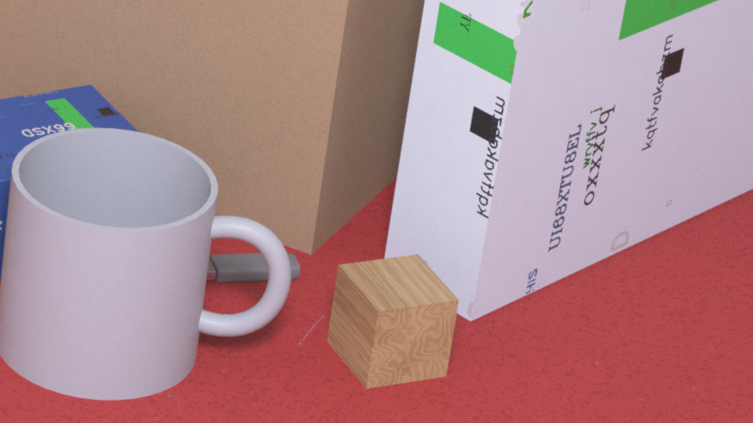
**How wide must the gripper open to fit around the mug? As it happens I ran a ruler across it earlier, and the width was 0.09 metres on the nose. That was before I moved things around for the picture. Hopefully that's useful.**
0.09 metres

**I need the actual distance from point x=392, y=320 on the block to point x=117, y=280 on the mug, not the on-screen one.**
0.09 metres

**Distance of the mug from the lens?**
1.09 metres

